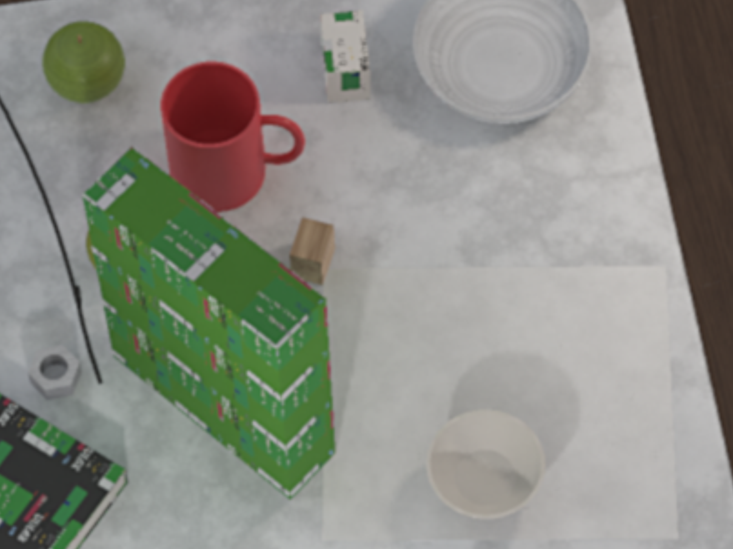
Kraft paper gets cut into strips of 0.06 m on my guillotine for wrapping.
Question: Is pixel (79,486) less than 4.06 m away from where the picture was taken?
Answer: Yes.

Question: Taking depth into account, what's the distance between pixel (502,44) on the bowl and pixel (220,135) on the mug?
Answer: 0.26 m.

